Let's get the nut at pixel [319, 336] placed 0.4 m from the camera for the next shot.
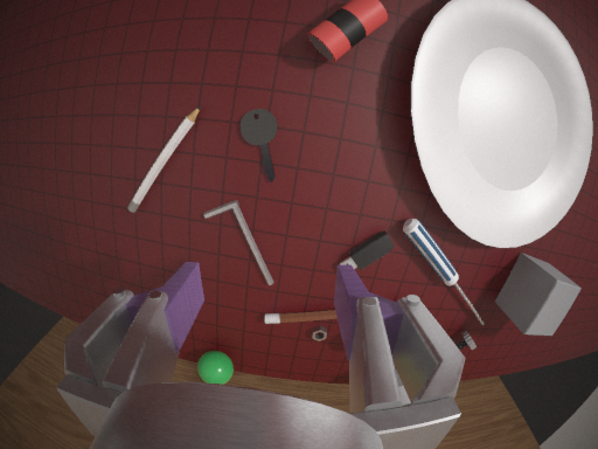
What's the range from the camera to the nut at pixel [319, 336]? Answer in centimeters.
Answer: 24.4
